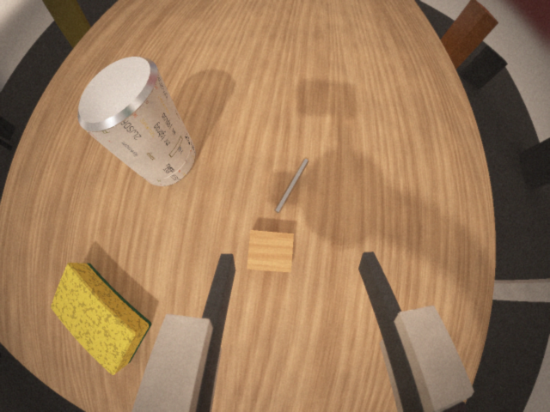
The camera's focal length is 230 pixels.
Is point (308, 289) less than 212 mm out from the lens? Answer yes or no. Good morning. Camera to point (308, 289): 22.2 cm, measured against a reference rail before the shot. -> no
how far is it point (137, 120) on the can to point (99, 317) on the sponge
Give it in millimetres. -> The 3D distance between point (137, 120) on the can and point (99, 317) on the sponge comes to 189 mm.
